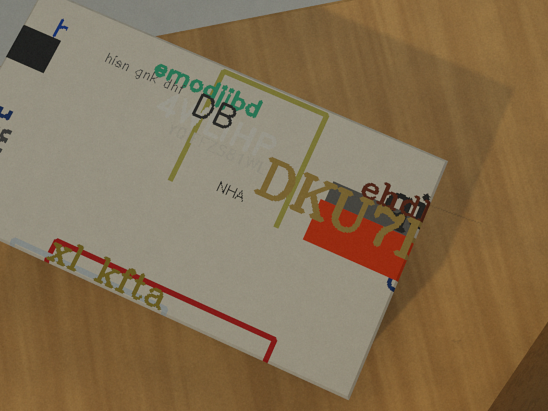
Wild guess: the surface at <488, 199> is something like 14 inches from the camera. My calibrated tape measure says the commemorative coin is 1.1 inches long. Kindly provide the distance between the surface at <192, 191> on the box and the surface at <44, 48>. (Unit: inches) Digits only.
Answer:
2.4
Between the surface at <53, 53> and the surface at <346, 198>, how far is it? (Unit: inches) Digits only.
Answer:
3.7
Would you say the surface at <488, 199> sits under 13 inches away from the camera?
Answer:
Yes.
